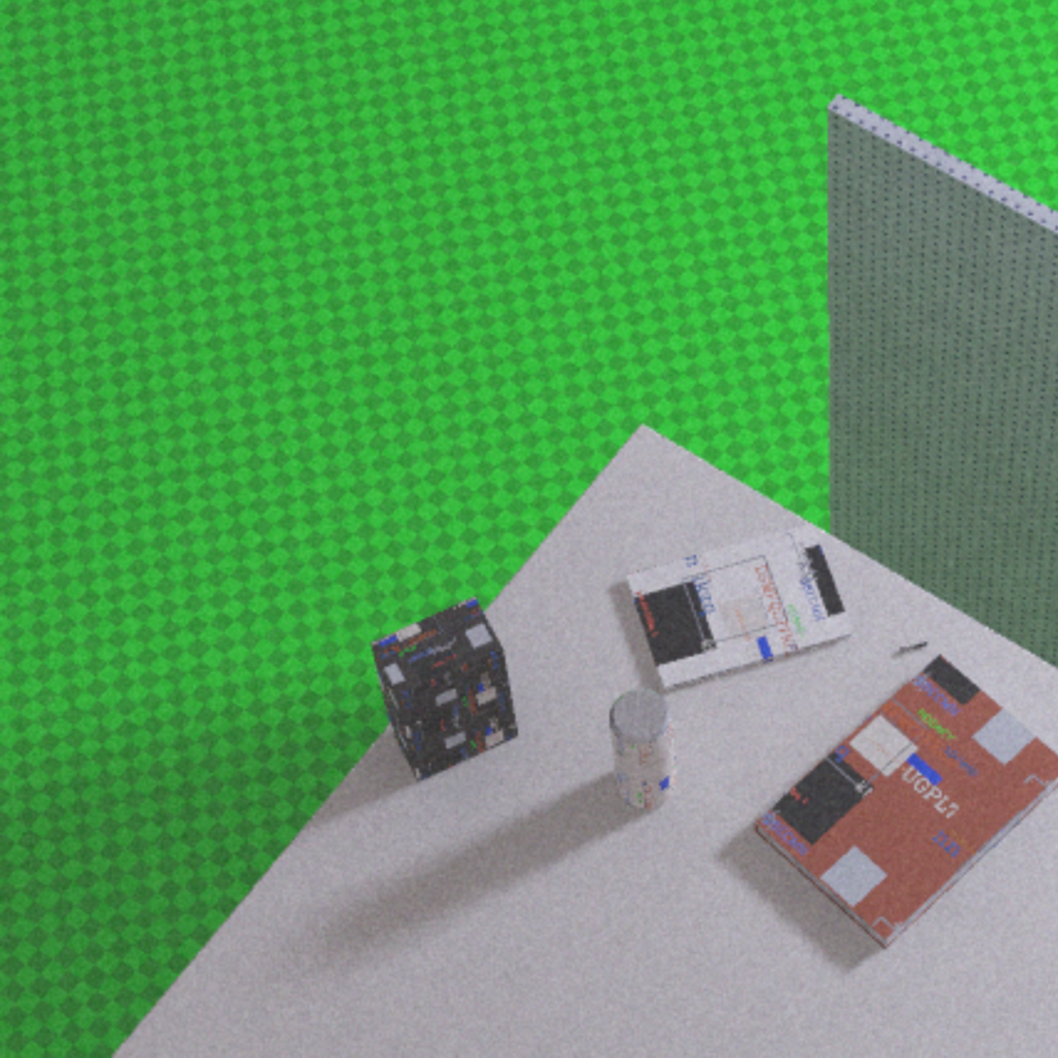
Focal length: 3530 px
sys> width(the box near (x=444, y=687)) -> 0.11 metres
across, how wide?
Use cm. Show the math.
True size = 11.0 cm (given)
Answer: 11.0 cm
